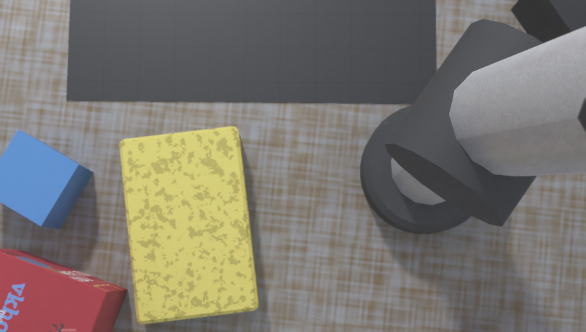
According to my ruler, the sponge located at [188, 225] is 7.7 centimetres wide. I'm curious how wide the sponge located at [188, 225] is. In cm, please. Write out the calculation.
Actual span ~ 7.7 cm (as stated)
Answer: 7.7 cm
